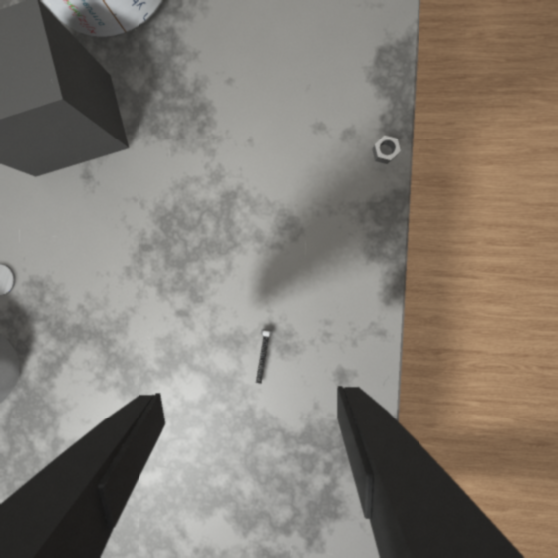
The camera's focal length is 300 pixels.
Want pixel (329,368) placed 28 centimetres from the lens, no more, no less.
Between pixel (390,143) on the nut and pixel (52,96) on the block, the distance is 17.2 centimetres.
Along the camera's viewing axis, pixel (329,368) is 17.9 centimetres out.
